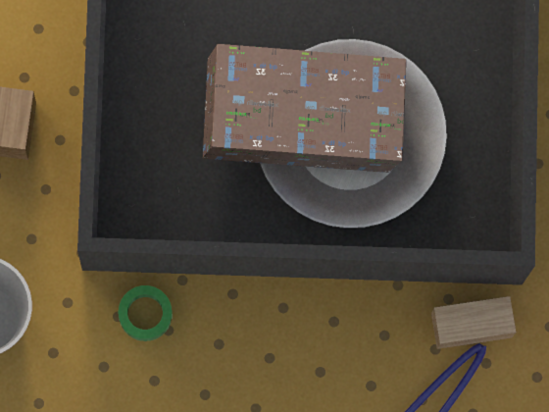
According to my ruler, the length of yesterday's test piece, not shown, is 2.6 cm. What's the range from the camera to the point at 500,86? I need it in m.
~3.06 metres
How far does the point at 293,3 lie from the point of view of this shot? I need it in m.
~3.07 metres
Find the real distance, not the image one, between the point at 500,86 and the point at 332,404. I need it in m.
~0.33 metres
